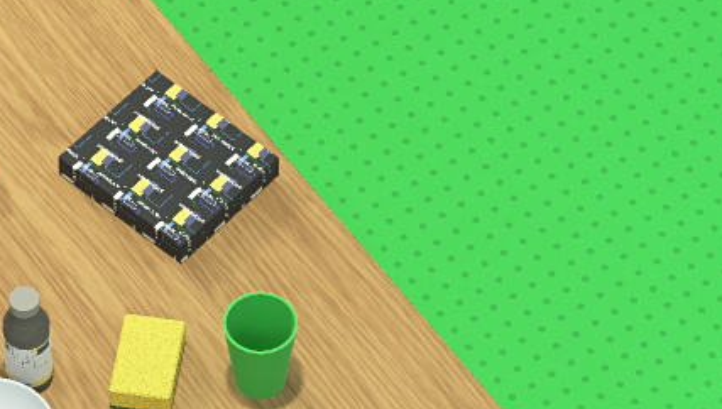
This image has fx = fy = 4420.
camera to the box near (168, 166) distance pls 4.61 meters.
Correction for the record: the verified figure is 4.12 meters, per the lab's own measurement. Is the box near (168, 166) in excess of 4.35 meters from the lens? No.
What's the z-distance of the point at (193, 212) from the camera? 4.09 meters.
